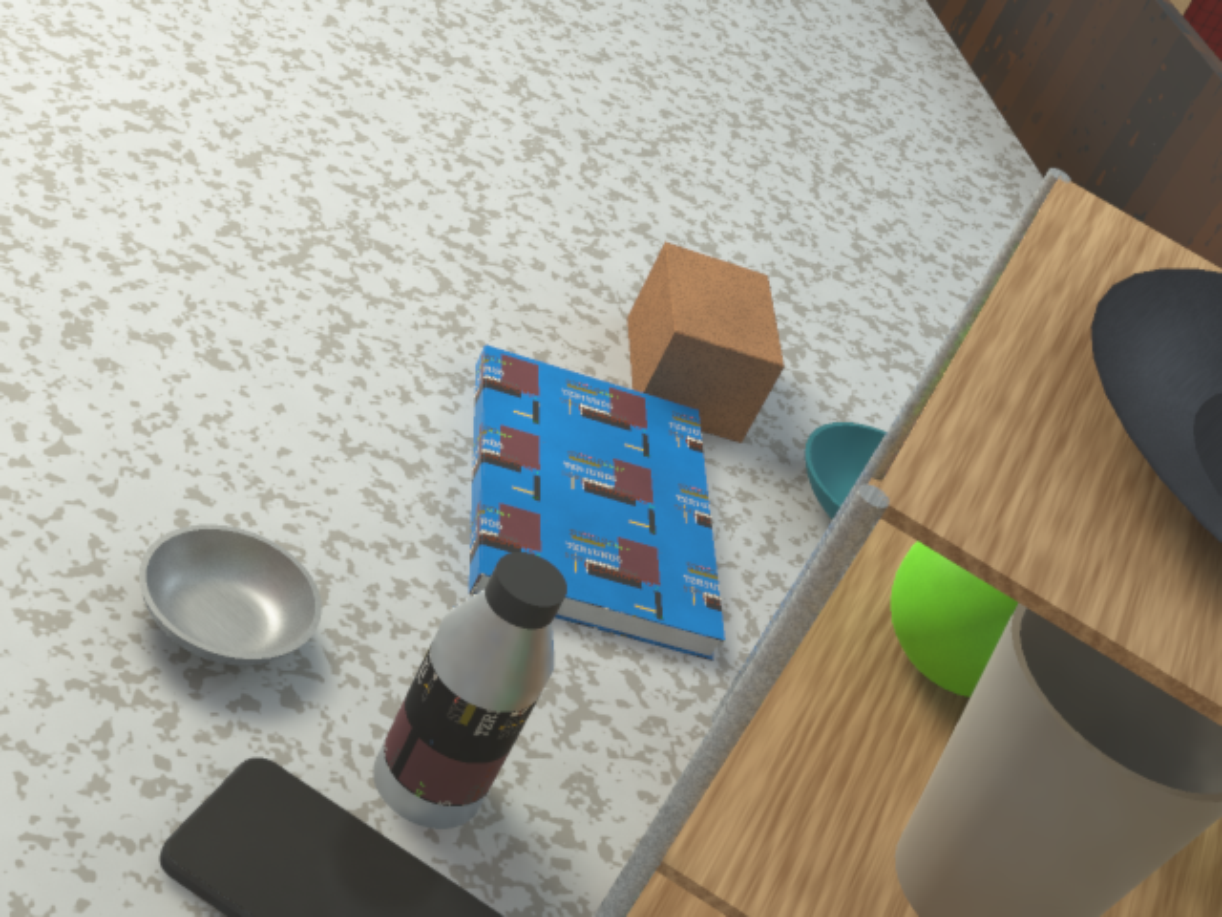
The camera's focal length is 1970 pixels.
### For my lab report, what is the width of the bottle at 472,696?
4.7 cm

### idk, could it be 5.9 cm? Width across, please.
4.7 cm

